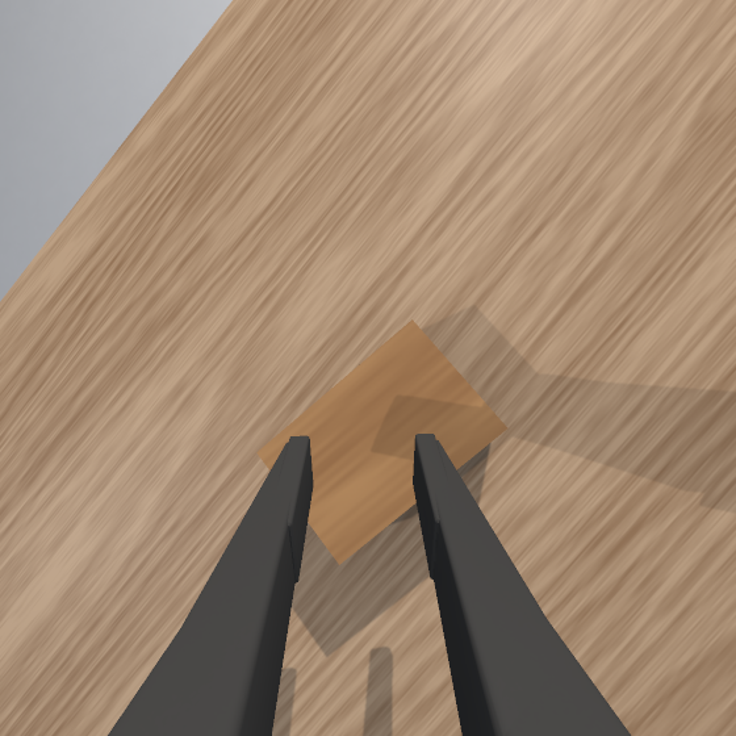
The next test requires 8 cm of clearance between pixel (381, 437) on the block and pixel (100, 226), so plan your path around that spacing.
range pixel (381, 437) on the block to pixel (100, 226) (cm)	19.2
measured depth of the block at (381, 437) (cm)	14.7
